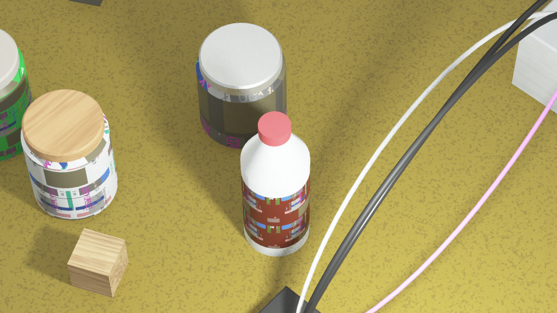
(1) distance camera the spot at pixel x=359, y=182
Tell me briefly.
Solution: Looks like 1.5 metres.
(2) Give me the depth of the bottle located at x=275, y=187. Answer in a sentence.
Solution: I'd say 1.51 metres.
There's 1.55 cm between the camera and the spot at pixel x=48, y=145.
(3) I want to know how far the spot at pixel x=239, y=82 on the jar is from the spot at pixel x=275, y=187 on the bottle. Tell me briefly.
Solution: About 0.14 metres, straight-line.
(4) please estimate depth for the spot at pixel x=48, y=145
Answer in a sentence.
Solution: 1.55 cm can't be right. It looks like about 1.55 metres.
